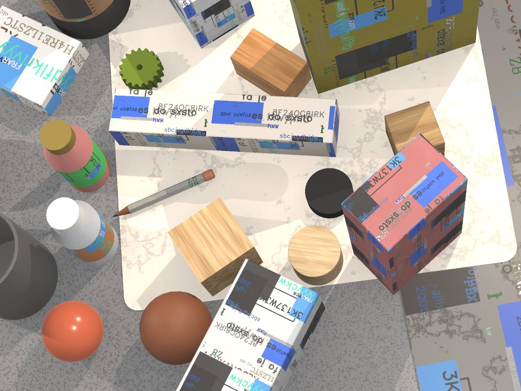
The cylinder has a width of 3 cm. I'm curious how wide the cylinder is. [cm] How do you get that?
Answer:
Actual span = 3.0 cm (as stated)
No estimate is needed, so the answer is 3.0 cm.
